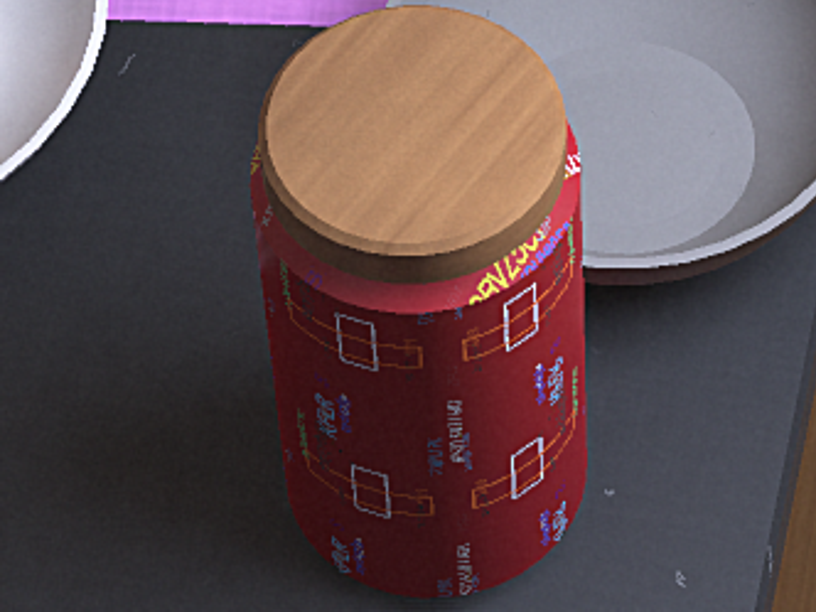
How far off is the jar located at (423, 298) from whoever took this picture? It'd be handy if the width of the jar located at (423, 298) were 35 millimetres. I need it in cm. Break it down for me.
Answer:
Real span ~ 7.2 cm
Opposite edges: (263, 304), (580, 297)
Apparent span = sqrt((580 - 263)**2 + (304 - 297)**2) = 317 px
Focal length ~ 4640 px
Distance = focal length * real span / apparent span = 4640 * 7.2 / 317 = 105.4 cm
